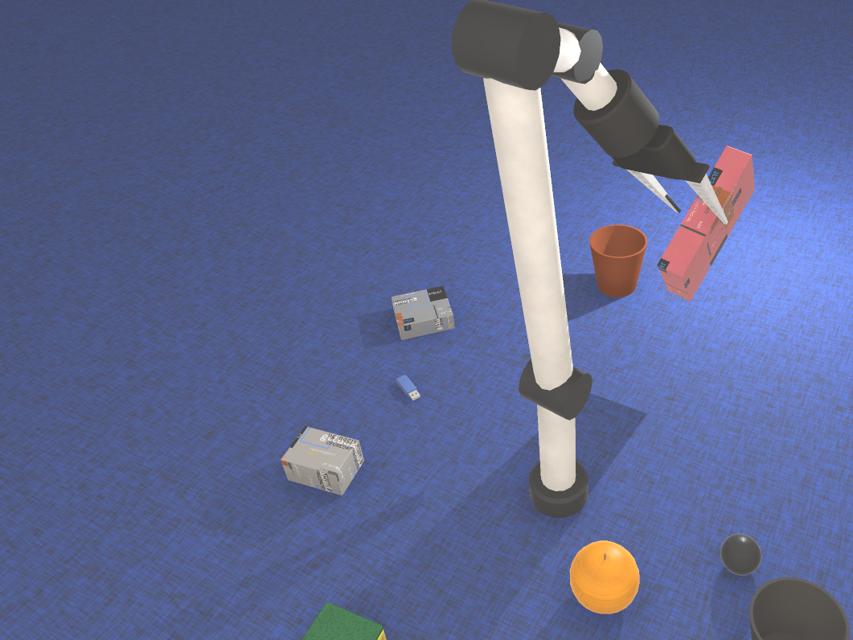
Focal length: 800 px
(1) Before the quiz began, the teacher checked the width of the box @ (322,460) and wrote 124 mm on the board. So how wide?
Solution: You said it's 124 mm.
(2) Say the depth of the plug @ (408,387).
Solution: Depth: 1530 mm.
